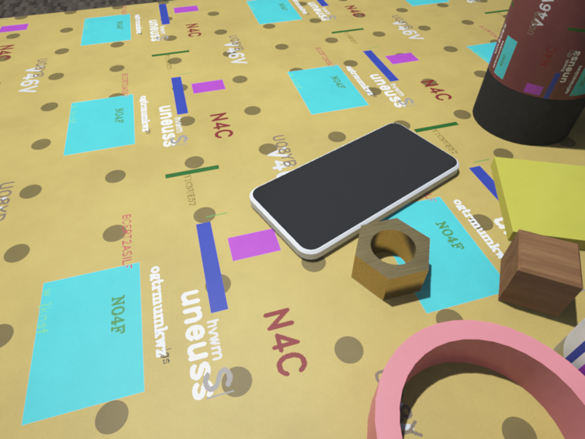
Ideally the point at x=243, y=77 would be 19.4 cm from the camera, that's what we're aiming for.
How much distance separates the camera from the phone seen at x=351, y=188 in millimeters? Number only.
271
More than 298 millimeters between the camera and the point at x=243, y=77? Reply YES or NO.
YES
